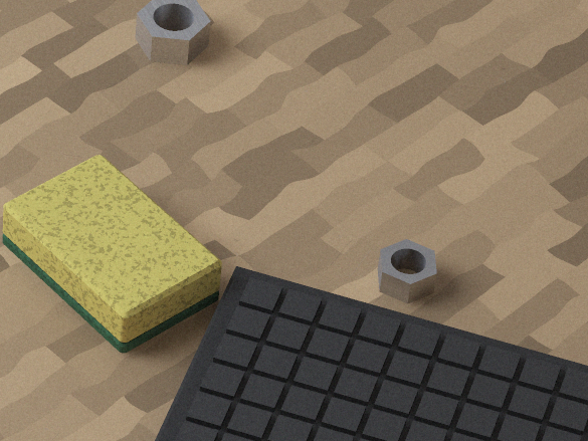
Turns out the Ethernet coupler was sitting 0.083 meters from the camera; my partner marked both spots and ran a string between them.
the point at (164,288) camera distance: 1.54 meters
